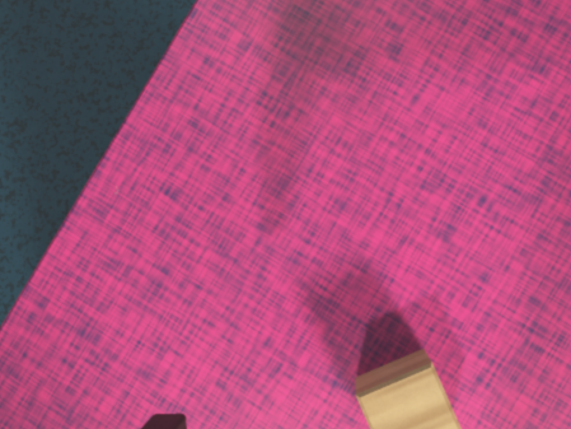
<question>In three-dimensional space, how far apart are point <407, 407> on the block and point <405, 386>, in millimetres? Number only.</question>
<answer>8</answer>
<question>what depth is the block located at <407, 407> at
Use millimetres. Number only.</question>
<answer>185</answer>
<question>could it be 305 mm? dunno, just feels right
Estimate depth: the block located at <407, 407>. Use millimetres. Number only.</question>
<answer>185</answer>
